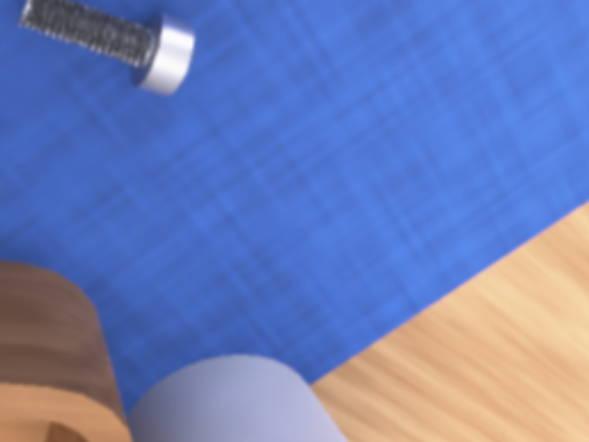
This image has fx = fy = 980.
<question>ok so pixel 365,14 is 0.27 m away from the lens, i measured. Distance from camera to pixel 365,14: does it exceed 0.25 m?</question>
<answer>Yes.</answer>
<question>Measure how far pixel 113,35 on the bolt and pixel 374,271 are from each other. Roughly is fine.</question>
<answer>Around 0.12 m.</answer>
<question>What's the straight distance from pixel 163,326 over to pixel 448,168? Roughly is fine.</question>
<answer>Around 0.1 m.</answer>
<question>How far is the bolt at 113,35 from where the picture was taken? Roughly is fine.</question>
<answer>Around 0.24 m.</answer>
